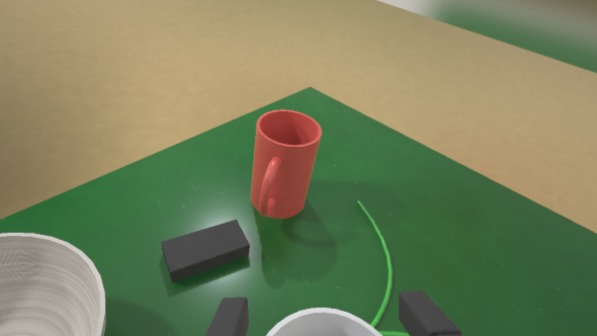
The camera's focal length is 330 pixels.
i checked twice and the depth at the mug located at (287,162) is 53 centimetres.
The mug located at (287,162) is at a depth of 53 centimetres.
